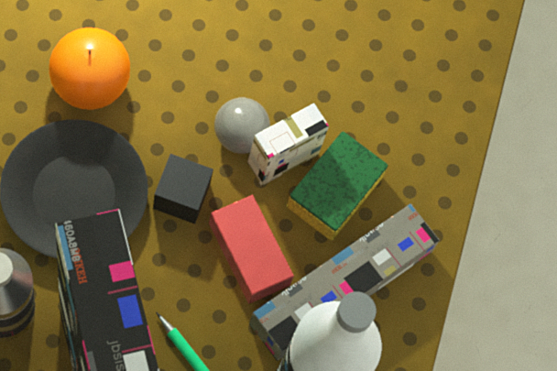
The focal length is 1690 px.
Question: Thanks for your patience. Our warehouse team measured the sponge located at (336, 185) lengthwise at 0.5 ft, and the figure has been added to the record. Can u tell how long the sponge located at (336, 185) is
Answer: 0.5 ft

